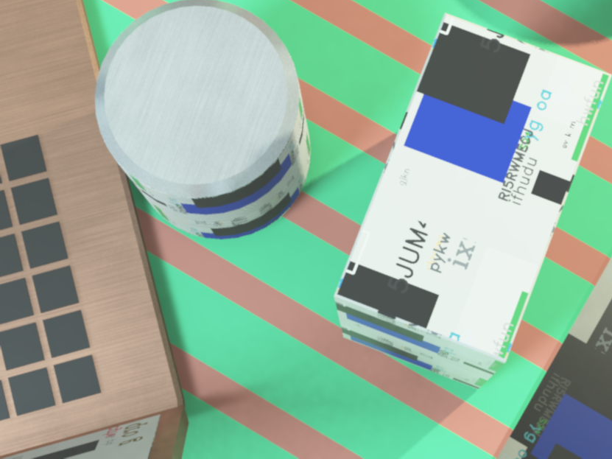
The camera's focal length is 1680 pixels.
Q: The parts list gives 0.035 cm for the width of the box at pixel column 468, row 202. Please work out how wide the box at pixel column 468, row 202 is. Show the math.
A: 0.035 cm can't be right, so I'll go by the picture.
Depth ≈ 55.2 cm
Endpoints: (382, 171), (552, 234)
Size in pixels = √((552 − 382)² + (234 − 171)²) = 181 px
True size = depth × size in pixels ÷ focal length = 55.2 × 181 ÷ 1680 = 5.9 cm
